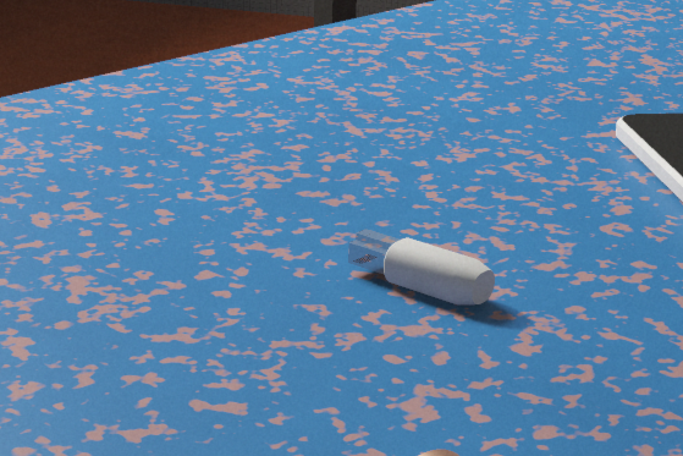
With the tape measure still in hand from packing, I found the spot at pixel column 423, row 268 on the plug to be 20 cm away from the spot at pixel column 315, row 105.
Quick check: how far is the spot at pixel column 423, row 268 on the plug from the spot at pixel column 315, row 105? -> The spot at pixel column 423, row 268 on the plug and the spot at pixel column 315, row 105 are 20 cm apart.
